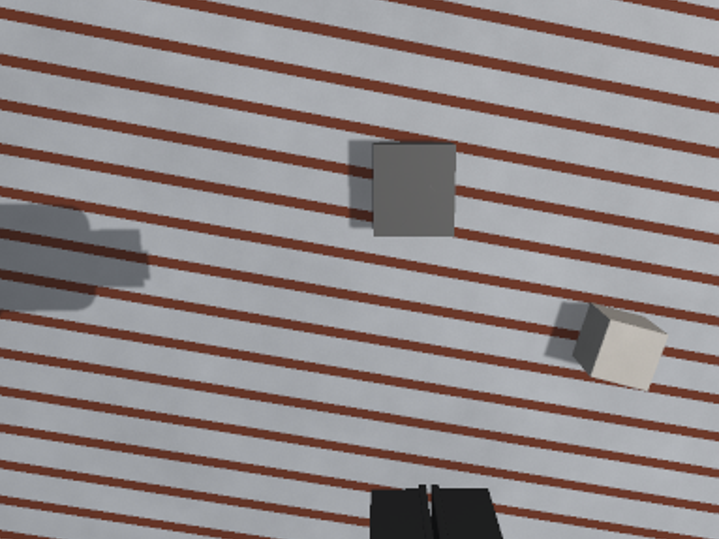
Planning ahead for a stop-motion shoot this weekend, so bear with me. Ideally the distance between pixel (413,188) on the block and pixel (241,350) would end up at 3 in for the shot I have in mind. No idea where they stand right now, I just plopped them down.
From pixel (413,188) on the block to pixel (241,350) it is 5 in.
